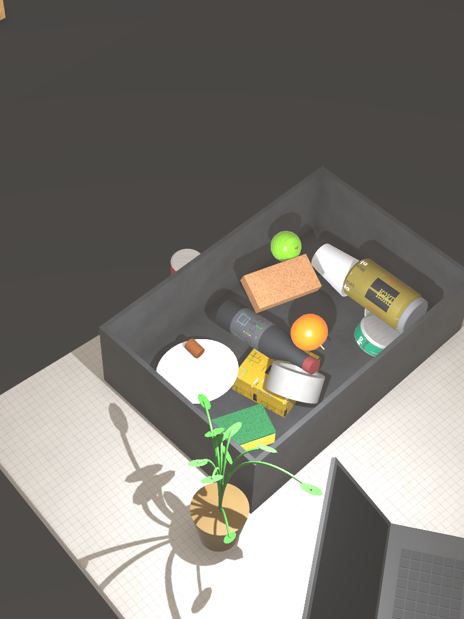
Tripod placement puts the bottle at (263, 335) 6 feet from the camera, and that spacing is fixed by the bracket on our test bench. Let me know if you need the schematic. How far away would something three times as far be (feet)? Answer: 18 feet
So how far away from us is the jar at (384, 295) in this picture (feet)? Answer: 6.1 feet
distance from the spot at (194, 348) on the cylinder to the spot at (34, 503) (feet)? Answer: 1.1 feet
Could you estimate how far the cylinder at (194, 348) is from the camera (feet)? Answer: 6.1 feet
